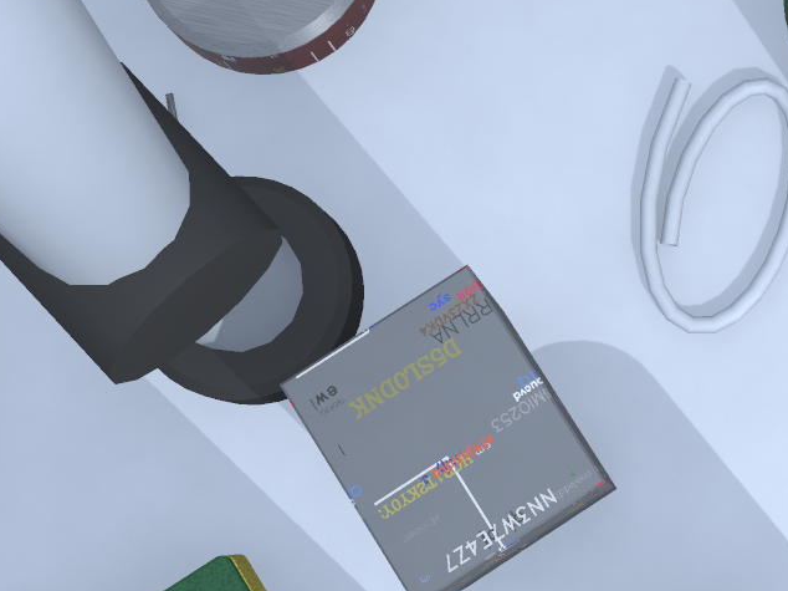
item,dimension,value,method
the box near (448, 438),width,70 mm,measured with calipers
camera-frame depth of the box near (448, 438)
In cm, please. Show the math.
Physical size = 7.0 cm, as given
Edge pixels: (350, 500), (544, 376)
Size in the image = √((544 - 350)² + (500 - 376)²) = 230 px
Focal length ≈ 1920 px
Depth = focal length × physical size / size in the image = 1920 × 7.0 / 230 = 58.4 cm
